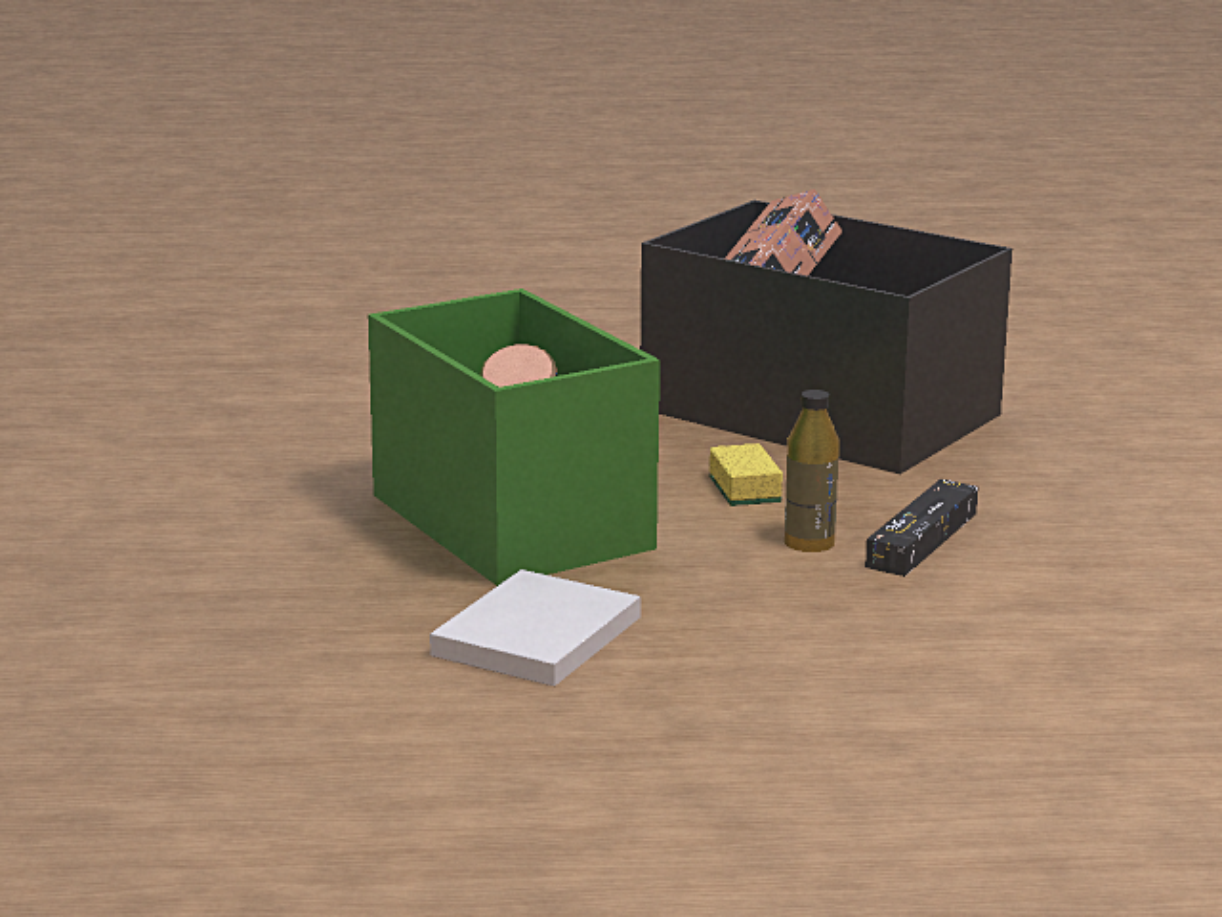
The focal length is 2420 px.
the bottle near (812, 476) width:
0.05m.
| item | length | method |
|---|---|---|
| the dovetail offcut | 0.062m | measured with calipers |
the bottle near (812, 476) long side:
0.18m.
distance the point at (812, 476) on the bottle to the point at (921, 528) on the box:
0.13m.
